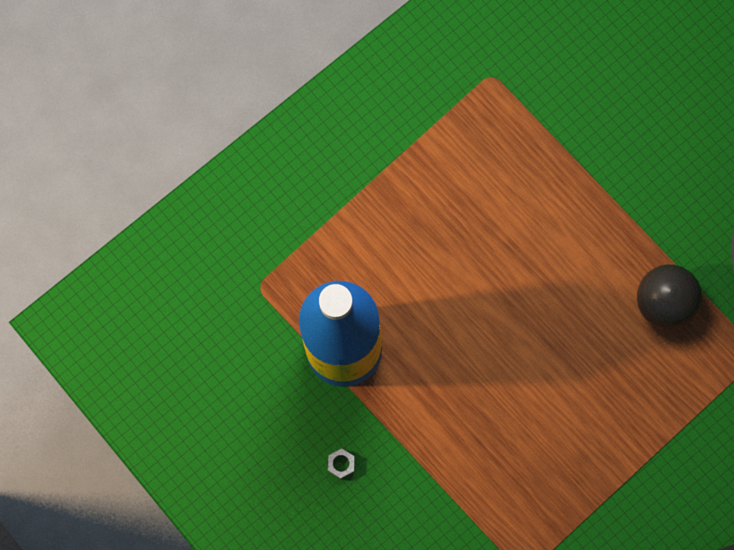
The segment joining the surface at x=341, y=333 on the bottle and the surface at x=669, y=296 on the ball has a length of 1.2 ft.
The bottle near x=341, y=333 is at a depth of 9.6 ft.
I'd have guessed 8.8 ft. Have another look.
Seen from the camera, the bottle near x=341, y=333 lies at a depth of 9.6 ft.
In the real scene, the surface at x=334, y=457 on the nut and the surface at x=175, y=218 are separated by 1 ft, point to point.
